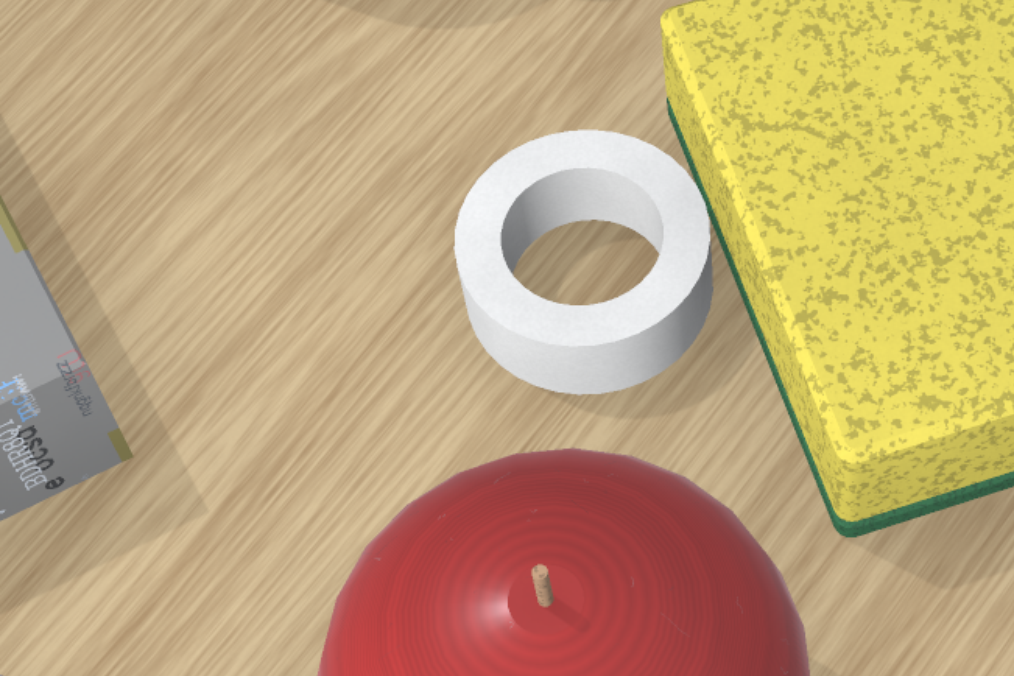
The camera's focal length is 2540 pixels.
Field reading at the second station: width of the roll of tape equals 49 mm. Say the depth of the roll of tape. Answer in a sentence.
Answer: Along the camera's viewing axis, the roll of tape is 509 mm out.
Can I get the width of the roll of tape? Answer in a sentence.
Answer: The span of the roll of tape from edge to edge is 49 mm.
